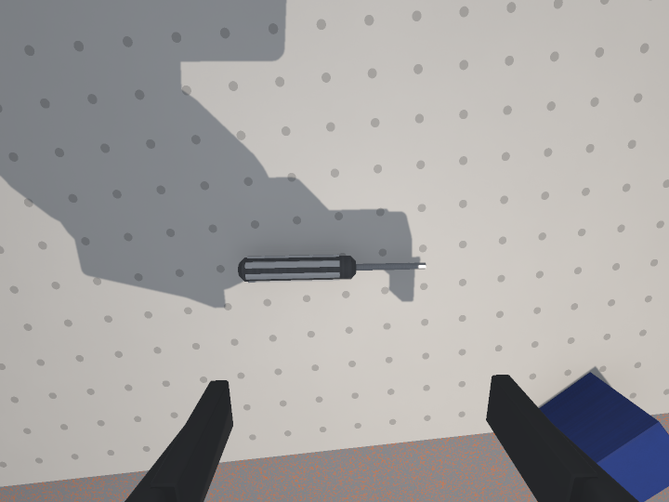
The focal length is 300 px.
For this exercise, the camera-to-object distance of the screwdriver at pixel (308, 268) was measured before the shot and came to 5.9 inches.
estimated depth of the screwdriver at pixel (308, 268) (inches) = 5.9
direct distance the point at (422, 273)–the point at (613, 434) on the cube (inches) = 4.9
